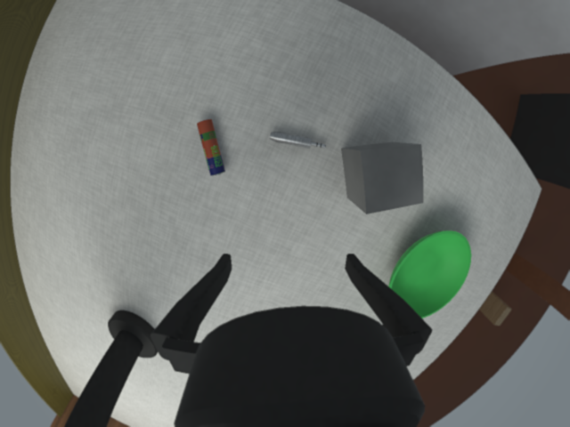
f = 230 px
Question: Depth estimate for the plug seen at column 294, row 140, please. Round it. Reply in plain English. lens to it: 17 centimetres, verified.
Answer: 17 centimetres from the camera.

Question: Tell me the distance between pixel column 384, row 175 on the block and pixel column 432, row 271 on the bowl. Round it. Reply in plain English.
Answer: Straight line: 16 centimetres.

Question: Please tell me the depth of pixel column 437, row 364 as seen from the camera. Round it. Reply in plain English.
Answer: That's 138 centimetres.

